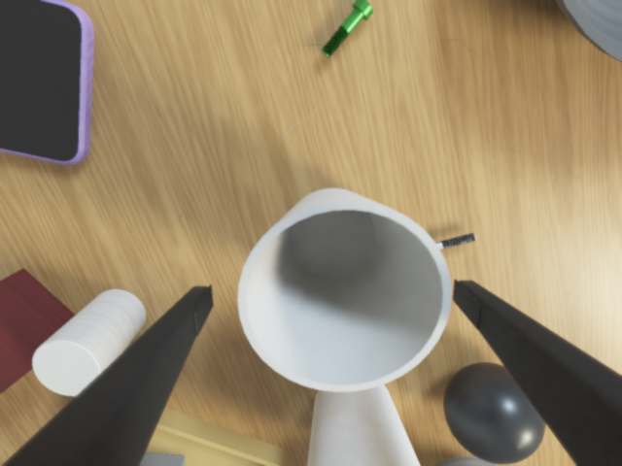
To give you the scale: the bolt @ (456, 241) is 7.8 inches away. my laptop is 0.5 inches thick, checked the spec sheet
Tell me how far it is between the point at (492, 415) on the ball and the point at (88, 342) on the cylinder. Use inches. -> around 7.8 inches
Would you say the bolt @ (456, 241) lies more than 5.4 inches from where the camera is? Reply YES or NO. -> YES
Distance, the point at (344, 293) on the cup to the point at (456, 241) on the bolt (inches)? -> around 2.6 inches
